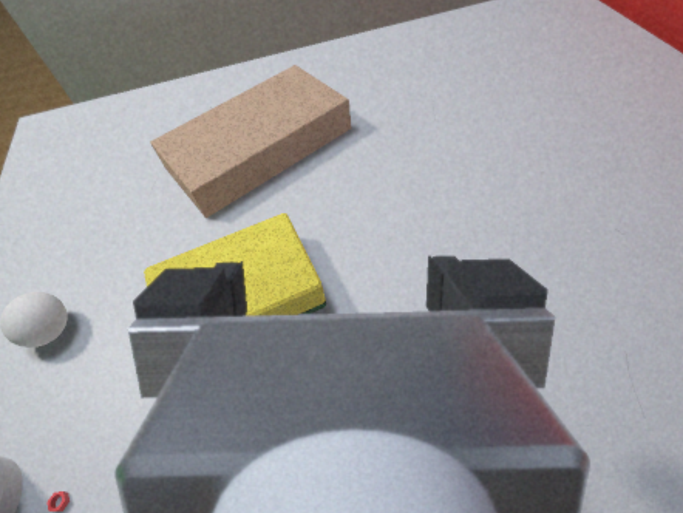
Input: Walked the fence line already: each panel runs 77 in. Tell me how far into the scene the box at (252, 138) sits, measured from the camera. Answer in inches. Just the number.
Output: 14
